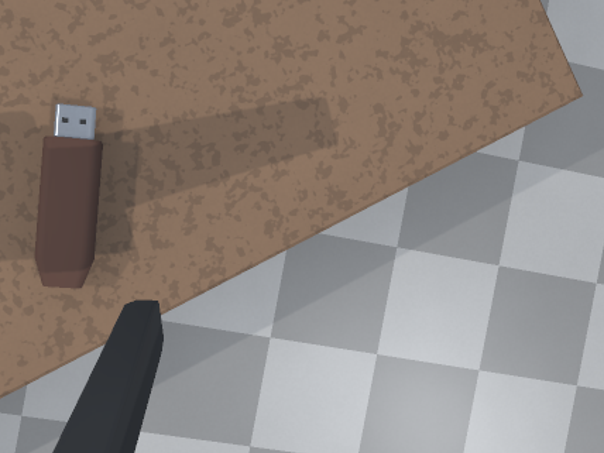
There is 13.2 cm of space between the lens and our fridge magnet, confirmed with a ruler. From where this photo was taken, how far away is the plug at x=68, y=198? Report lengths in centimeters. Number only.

14.3

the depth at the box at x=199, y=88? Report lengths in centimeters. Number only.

15.1

